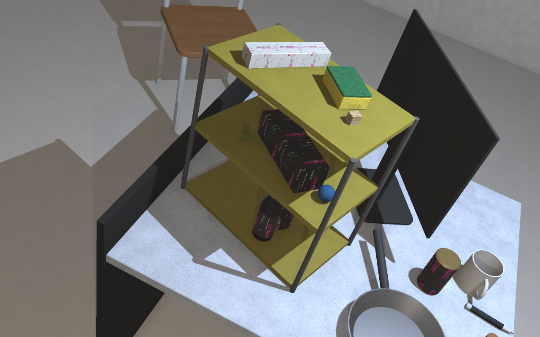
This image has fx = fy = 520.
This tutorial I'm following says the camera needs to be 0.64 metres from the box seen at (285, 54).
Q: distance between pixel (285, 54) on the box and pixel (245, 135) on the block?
Approximately 0.24 metres
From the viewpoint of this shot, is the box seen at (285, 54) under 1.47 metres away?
Yes
